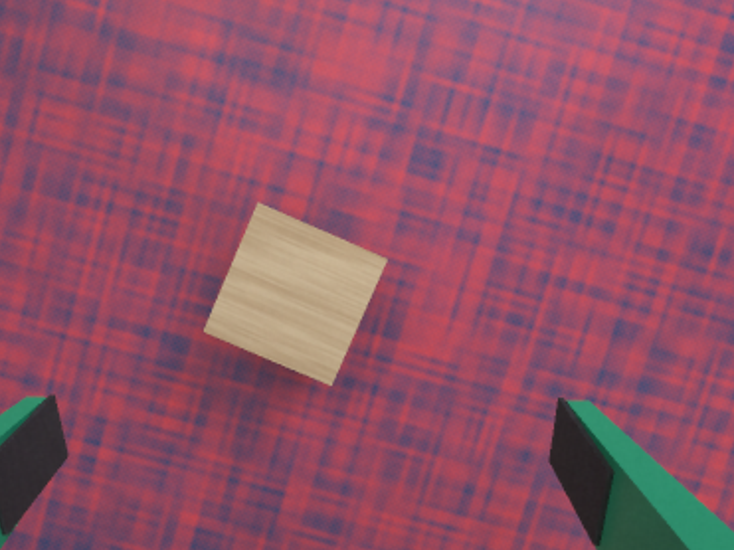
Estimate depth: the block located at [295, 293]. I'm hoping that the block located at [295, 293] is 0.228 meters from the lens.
Looks like 0.179 meters.

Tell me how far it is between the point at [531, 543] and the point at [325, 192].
0.186 meters or so.

